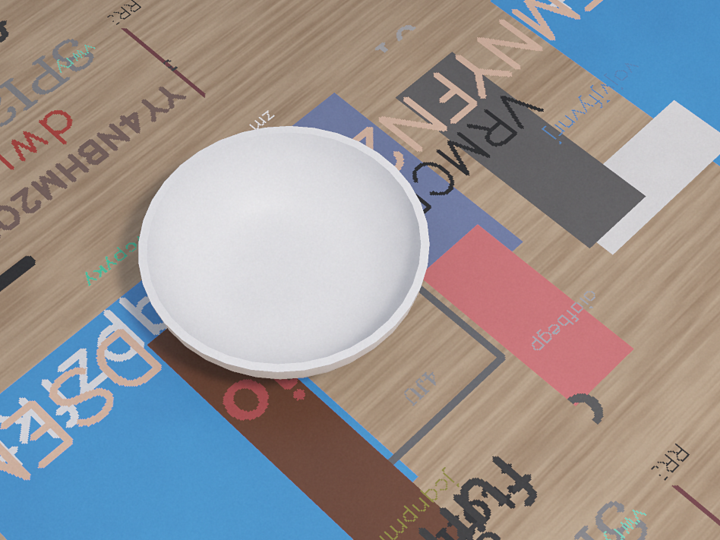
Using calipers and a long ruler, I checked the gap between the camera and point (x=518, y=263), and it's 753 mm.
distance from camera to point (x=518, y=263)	753 mm.
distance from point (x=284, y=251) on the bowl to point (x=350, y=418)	98 mm.
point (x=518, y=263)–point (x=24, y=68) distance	298 mm.
